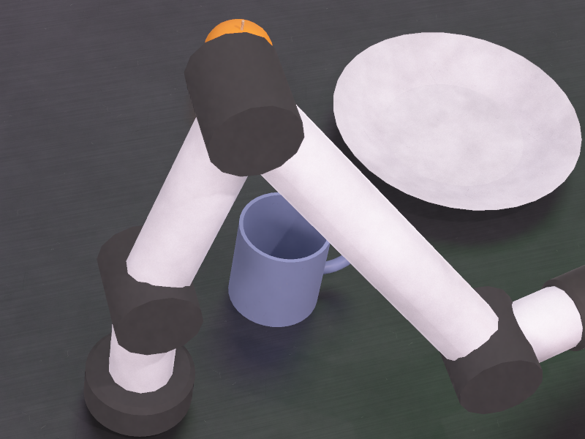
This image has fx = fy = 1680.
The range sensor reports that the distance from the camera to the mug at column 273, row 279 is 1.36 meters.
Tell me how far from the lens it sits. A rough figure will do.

1.36 meters.

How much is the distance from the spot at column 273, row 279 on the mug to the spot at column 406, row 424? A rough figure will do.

~0.16 meters.

